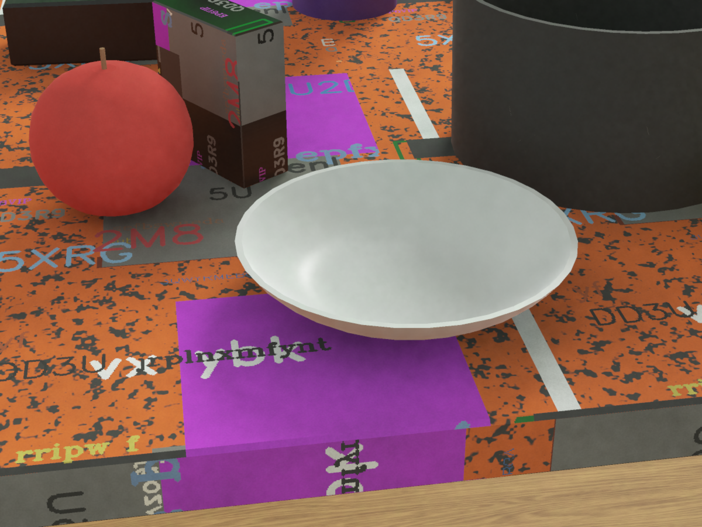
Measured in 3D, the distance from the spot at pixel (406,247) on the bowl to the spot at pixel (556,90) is 10.6 cm.
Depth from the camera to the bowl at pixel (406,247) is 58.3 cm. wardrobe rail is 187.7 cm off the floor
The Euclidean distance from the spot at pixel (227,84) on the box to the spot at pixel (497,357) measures 20.9 cm.
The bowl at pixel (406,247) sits 58.3 cm from the camera.
